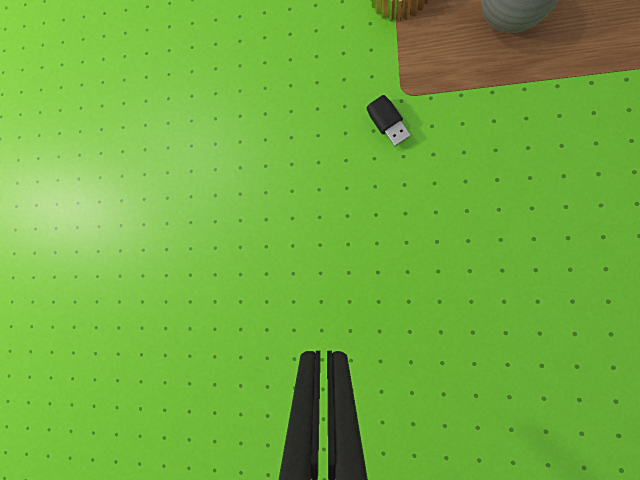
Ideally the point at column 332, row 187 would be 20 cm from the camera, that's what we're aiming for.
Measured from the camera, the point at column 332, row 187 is 23.9 cm away.
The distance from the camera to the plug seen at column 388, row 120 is 22.5 cm.
